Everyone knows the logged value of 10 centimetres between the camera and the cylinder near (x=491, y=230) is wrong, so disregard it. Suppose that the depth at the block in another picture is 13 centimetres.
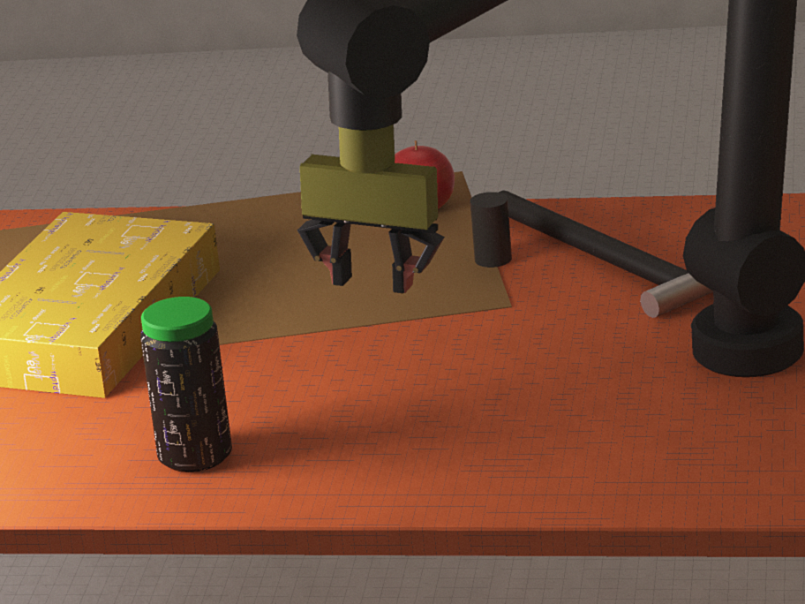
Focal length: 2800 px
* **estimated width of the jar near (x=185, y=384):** 7 centimetres
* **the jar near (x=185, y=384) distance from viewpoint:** 250 centimetres
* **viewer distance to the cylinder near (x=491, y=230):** 284 centimetres
